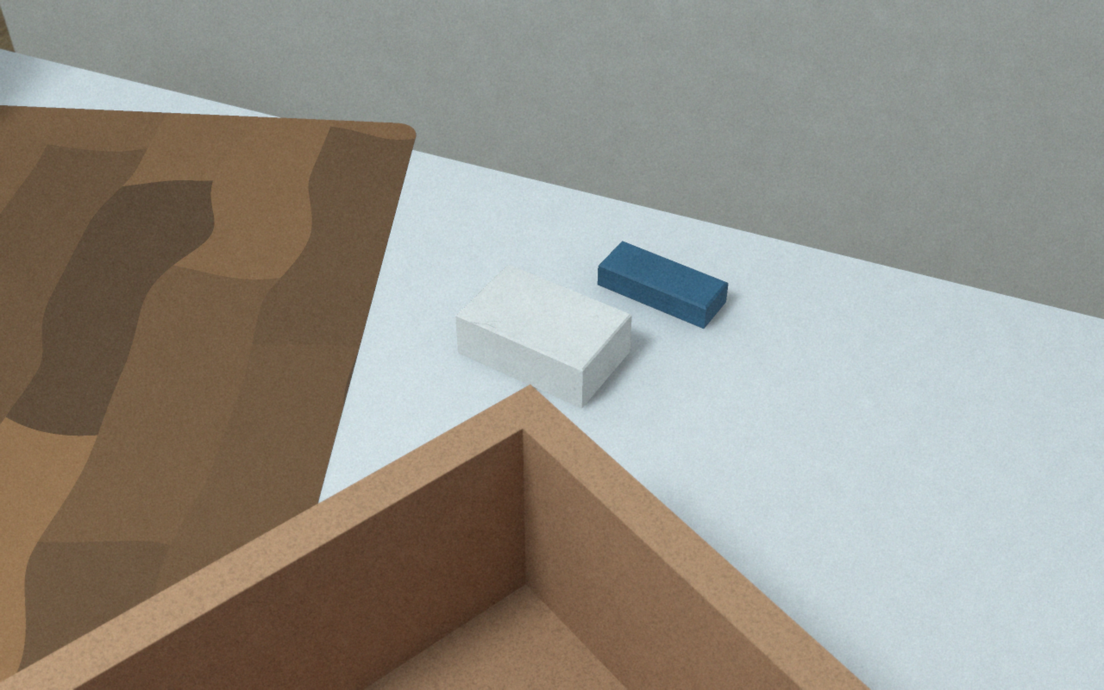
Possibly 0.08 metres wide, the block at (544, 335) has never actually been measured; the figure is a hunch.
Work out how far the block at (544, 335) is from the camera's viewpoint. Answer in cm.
47.1 cm.
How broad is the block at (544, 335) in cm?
3.9 cm.
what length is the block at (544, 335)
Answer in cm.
6 cm.
